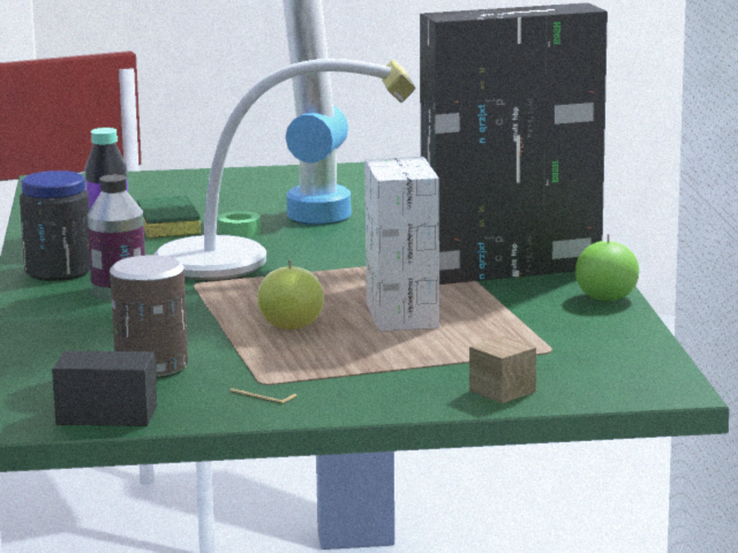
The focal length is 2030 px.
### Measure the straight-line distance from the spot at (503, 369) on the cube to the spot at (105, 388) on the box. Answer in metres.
0.38

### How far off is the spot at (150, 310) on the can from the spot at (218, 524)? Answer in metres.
1.81

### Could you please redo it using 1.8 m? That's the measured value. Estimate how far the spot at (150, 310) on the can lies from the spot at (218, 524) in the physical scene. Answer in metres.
1.8

